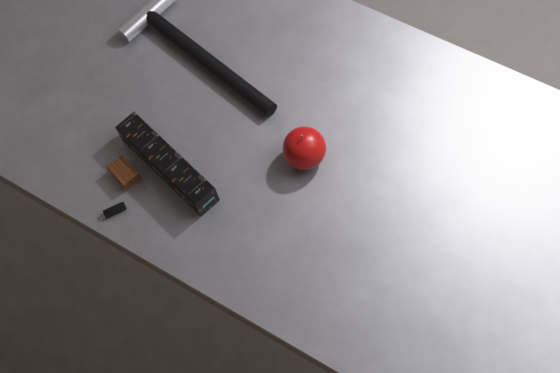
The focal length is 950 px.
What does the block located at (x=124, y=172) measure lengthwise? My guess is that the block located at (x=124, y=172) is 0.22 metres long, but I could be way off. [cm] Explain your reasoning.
Depth ≈ 144.0 cm
Endpoints: (114, 161), (134, 184)
Apparent span = sqrt((134 - 114)^2 + (184 - 161)^2) = 30 px
Real span = depth * apparent span / focal length = 144.0 * 30 / 950 = 4.5 cm
